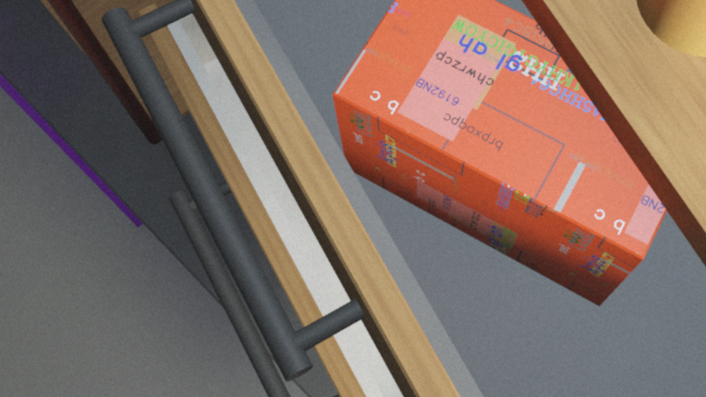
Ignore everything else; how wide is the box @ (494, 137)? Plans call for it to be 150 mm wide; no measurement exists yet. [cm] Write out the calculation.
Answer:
Distance from the camera ≈ 33.4 cm
Endpoints: (361, 51), (664, 216)
Size in the image = √((664 − 361)² + (216 − 51)²) = 345 px
Focal length ≈ 960 px
Physical size = distance from the camera × size in the image ÷ focal length = 33.4 × 345 ÷ 960 = 12.0 cm
